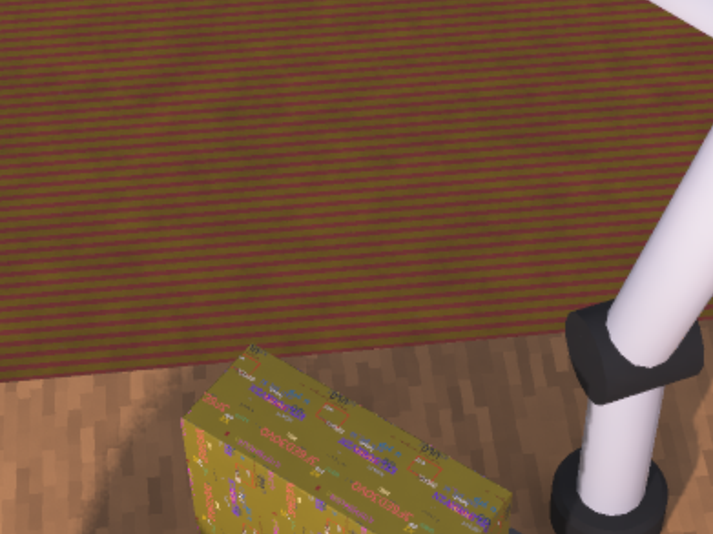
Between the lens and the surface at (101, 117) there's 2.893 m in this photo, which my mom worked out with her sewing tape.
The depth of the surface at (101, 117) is 2.893 m.
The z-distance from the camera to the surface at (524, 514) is 1.327 m.
